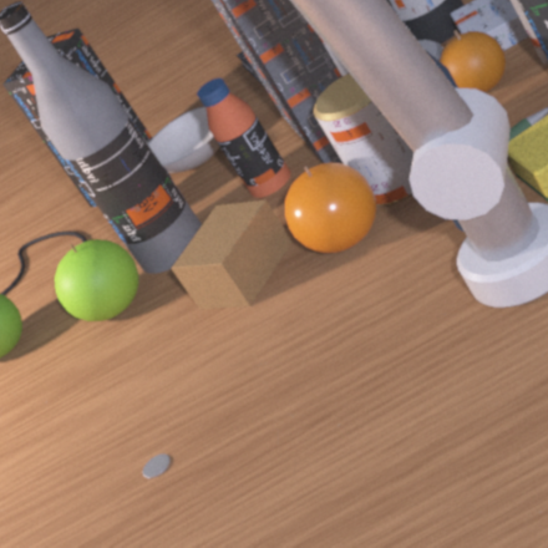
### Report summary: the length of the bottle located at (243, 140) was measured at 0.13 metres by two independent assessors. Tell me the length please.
0.13 metres

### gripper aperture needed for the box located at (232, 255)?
about 0.08 metres

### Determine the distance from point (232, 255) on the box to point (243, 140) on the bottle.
about 0.17 metres

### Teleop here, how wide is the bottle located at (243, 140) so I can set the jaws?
about 0.05 metres

